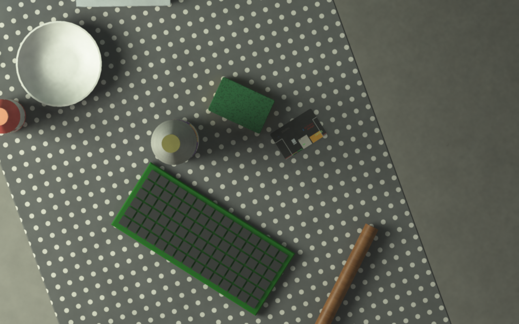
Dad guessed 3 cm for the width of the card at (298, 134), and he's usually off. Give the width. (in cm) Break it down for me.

Depth ≈ 387.3 cm
Opposite edges: (290, 121), (306, 146)
Size in pixels = √((306 − 290)² + (146 − 121)²) = 30 px
Focal length ≈ 2200 px
Real size = depth × size in pixels / focal length = 387.3 × 30 / 2200 = 5.3 cm
